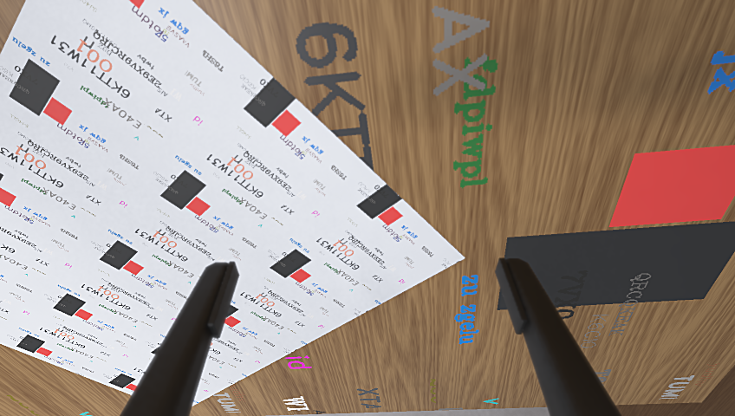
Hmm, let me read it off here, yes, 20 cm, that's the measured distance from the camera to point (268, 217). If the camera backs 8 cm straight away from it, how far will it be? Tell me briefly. That comes to 28 cm.
